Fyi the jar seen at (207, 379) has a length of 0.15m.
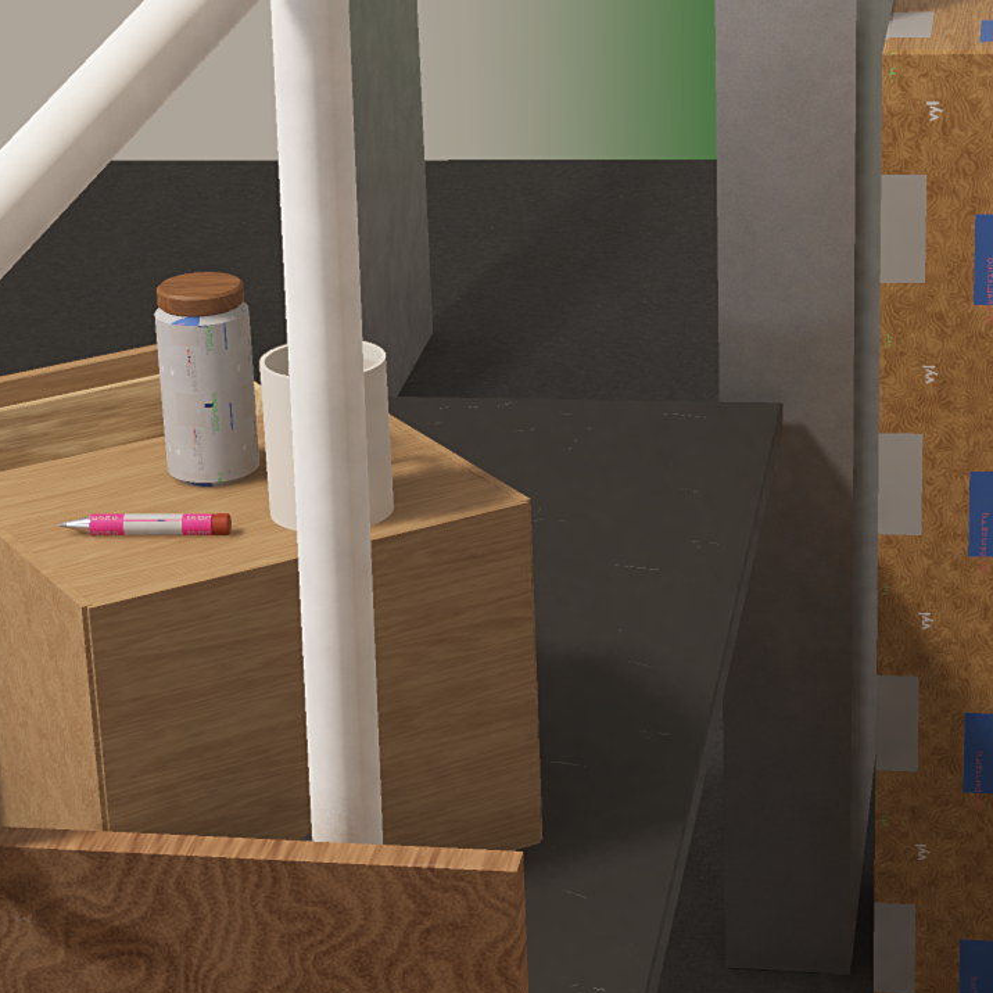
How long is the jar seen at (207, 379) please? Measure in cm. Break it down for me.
True size ≈ 15.0 cm (as stated)
So the length is 15.0 cm.
